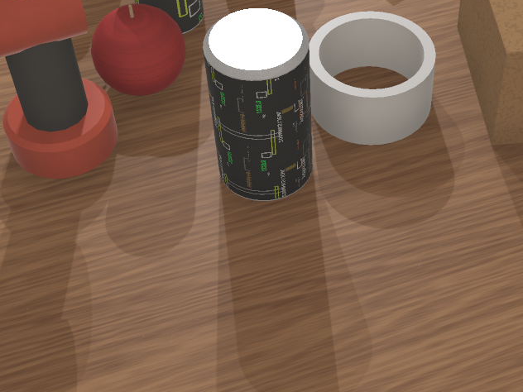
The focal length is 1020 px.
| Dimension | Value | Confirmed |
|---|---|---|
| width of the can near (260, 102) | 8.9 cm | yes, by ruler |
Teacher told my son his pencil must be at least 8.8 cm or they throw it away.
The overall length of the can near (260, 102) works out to 18.3 cm.
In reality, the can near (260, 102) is 8.9 cm wide.
